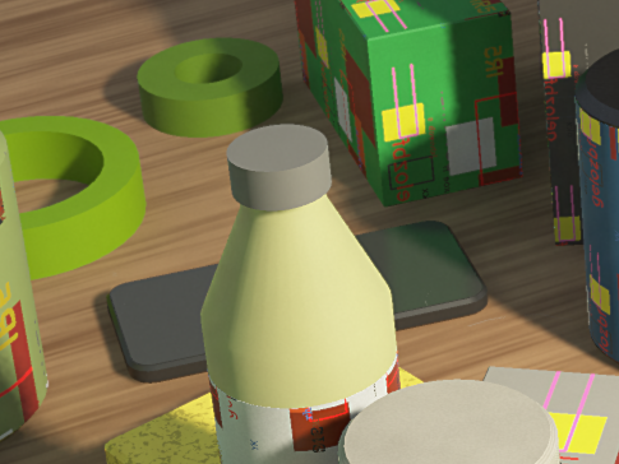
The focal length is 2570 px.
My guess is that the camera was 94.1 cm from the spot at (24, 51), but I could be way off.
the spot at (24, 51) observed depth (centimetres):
127
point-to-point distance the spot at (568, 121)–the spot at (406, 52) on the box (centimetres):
8.1
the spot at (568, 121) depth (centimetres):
102.1
